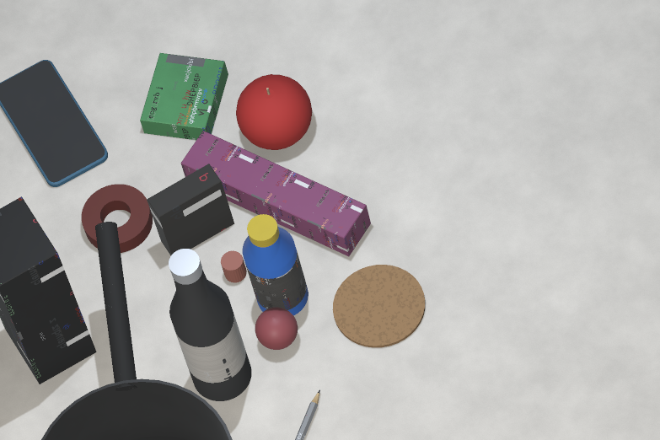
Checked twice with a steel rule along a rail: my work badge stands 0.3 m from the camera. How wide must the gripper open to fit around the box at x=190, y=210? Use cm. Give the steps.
Depth ≈ 403.4 cm
Edges: (157, 230), (224, 192)
Size in pixels = √((224 − 157)² + (230 − 192)²) = 77 px
Focal length ≈ 4010 px
Real size = depth × size in pixels ÷ focal length = 403.4 × 77 ÷ 4010 = 7.7 cm
